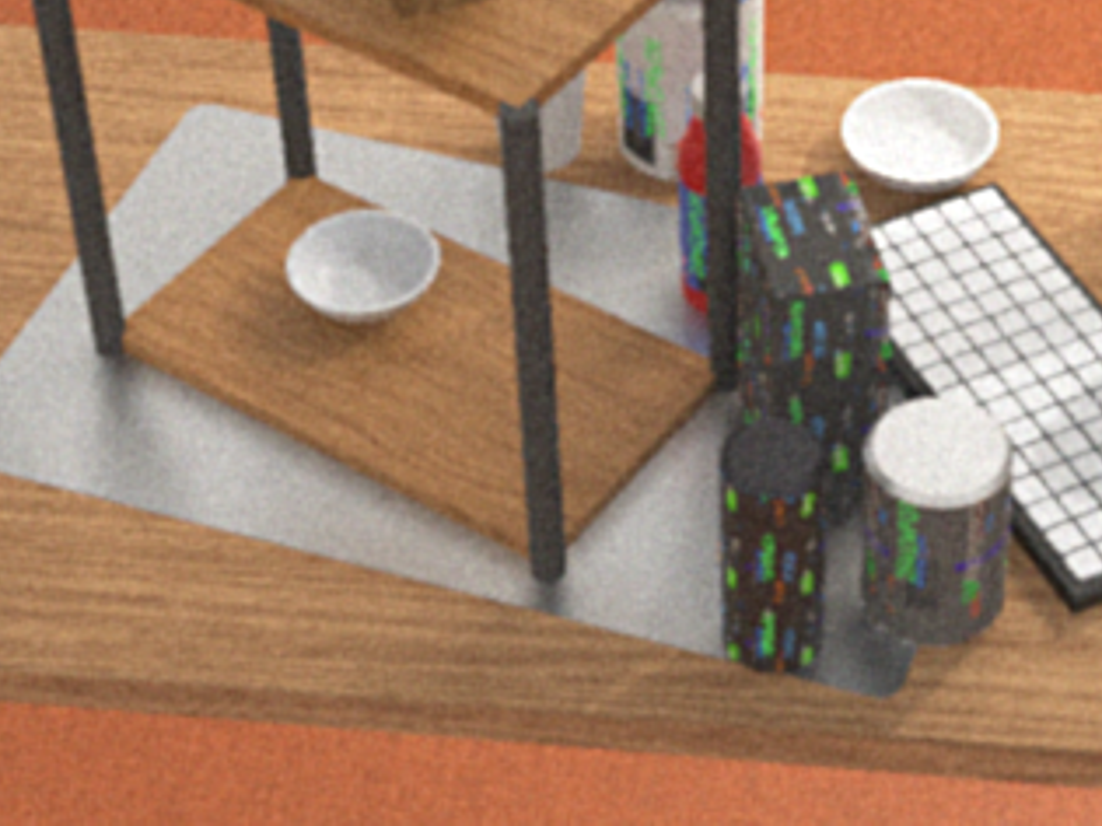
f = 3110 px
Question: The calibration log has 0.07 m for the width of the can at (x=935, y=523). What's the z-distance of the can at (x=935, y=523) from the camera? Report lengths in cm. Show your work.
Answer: Physical size = 7.0 cm (from the question)
Endpoints: (866, 520), (1009, 525)
Apparent size = √((1009 − 866)² + (525 − 520)²) = 143 px
Distance = focal length × physical size ÷ apparent size = 3110 × 7.0 ÷ 143 = 152.2 cm
